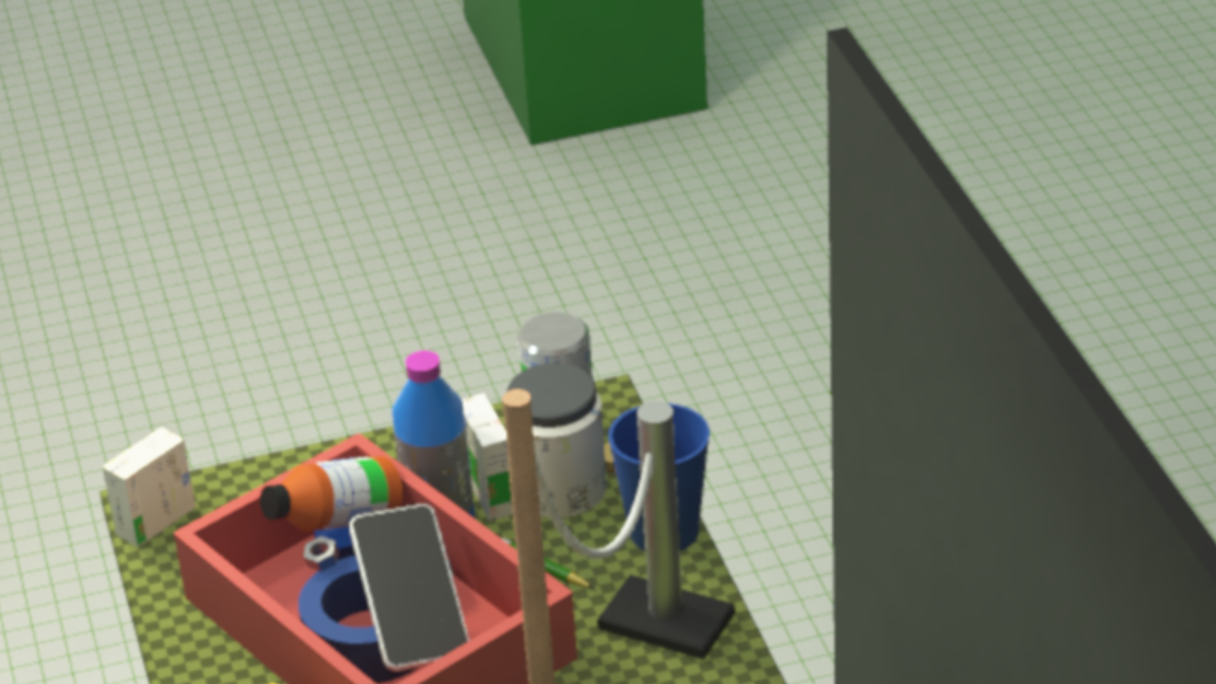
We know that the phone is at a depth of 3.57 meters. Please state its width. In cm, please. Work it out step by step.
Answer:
Distance = 357.0 cm (from the question)
Edge pixels: (367, 597), (451, 575)
Size in the image = √((451 − 367)² + (597 − 575)²) = 87 px
Focal length ≈ 3100 px
Actual size = distance × size in the image / focal length = 357.0 × 87 / 3100 = 10.0 cm
